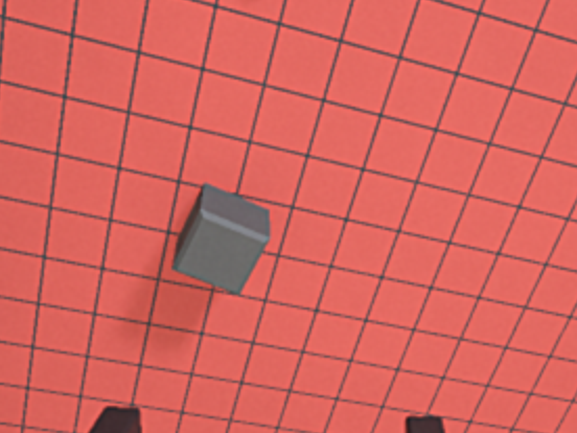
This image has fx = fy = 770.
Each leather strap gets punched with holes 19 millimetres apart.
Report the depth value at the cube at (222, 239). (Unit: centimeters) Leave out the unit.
20.3

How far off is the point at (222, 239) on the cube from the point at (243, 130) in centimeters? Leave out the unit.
3

